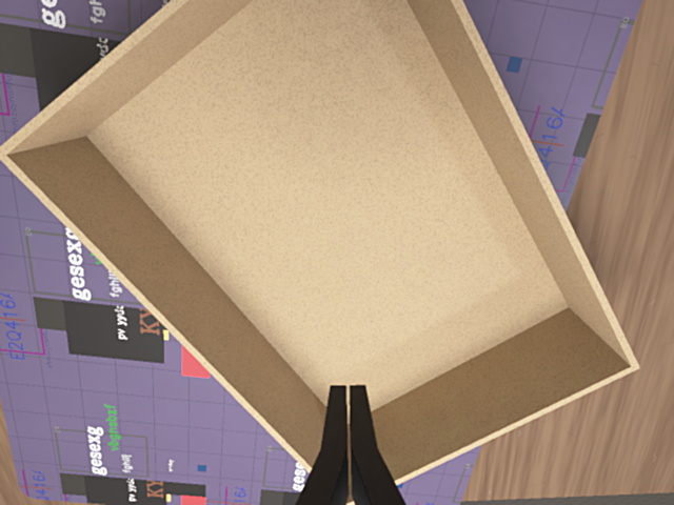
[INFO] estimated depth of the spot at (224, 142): 28 centimeters
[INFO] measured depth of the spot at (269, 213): 30 centimeters
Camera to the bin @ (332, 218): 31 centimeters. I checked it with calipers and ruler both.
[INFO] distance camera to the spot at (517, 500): 180 centimeters
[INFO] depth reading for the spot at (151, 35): 20 centimeters
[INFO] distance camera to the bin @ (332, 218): 31 centimeters
